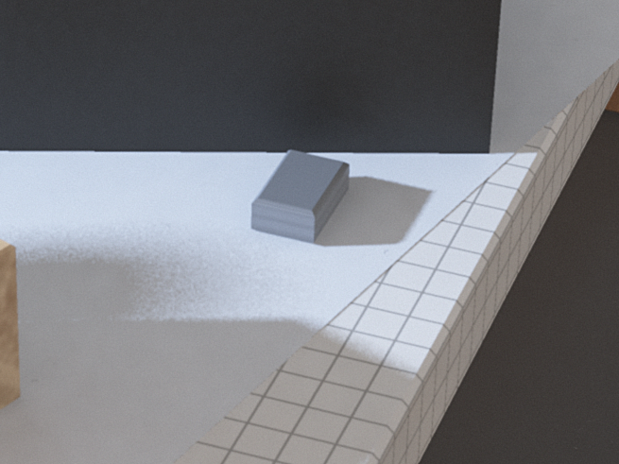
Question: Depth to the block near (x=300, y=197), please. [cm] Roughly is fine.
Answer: It's 74 centimeters away.

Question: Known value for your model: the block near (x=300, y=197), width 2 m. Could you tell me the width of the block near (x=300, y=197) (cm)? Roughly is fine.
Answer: Roughly 2 centimeters. The 2 m figure must have the wrong number or unit.

